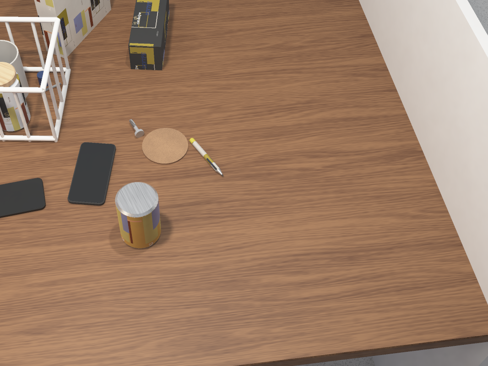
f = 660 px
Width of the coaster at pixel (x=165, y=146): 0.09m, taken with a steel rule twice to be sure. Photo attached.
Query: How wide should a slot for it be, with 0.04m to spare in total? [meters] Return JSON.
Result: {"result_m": 0.13}
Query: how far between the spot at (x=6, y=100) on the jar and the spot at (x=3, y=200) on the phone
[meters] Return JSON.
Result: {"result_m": 0.19}
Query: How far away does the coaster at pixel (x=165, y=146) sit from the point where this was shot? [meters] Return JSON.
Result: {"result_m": 1.29}
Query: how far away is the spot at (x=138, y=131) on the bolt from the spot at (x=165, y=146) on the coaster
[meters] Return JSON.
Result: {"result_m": 0.06}
